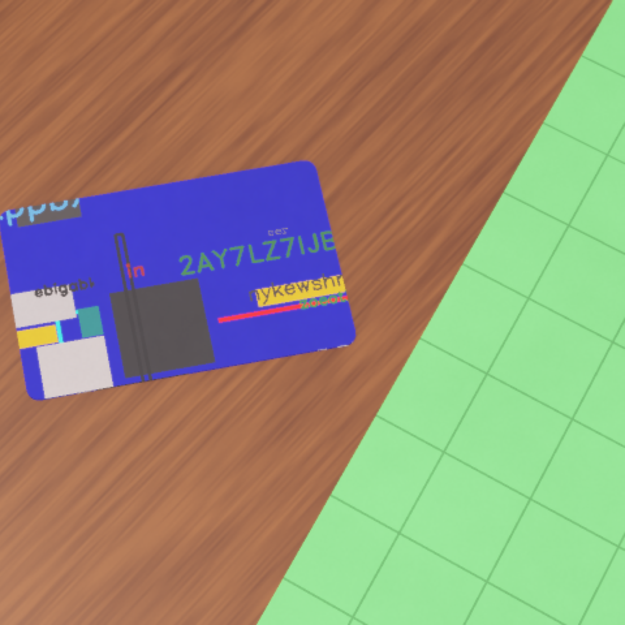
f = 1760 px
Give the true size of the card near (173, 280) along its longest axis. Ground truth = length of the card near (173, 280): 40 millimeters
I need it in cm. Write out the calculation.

Actual size ≈ 4.0 cm (given)
So the length is 4.0 cm.
